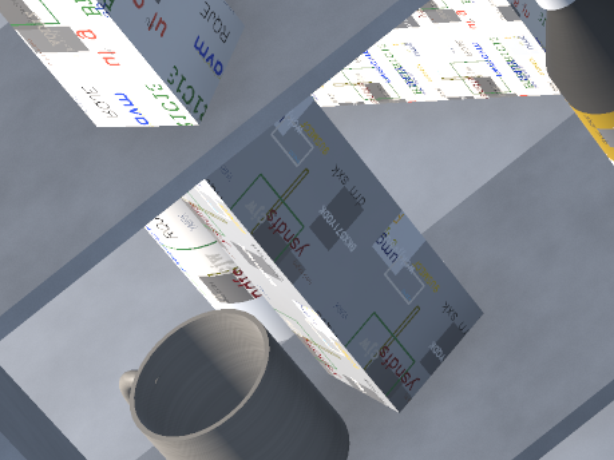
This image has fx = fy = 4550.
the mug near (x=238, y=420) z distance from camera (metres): 2.46
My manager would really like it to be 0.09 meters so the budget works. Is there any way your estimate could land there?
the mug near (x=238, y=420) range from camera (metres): 2.46
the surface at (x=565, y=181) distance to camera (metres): 2.58
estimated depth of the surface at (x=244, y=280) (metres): 2.6
